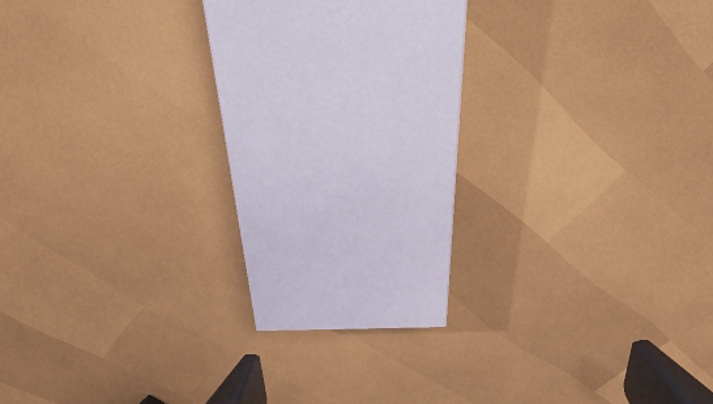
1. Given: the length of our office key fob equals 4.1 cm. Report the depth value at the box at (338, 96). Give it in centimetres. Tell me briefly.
The box at (338, 96) sits about 14.3 cm away.
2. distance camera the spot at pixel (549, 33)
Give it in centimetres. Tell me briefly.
About 15.3 cm.
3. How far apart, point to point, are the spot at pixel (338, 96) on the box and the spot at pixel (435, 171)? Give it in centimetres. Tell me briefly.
roughly 3.7 cm
